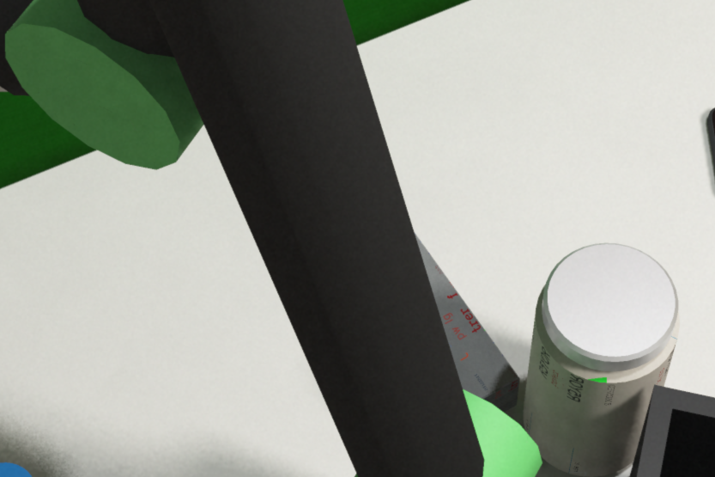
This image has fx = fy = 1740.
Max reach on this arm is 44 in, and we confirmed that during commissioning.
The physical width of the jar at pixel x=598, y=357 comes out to 2.8 in.
